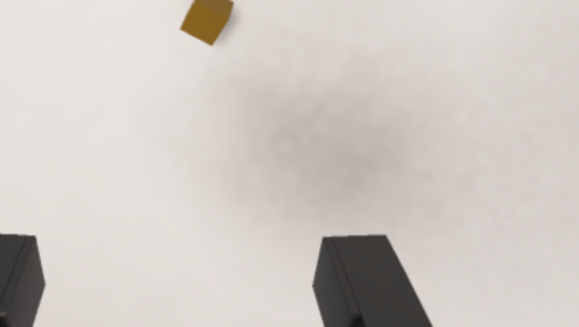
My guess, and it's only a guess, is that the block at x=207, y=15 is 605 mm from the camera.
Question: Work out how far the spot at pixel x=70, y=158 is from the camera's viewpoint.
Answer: ~352 mm

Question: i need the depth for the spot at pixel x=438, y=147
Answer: ~320 mm

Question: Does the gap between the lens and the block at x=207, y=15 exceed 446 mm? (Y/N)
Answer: N

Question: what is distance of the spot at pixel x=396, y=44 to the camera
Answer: ~270 mm

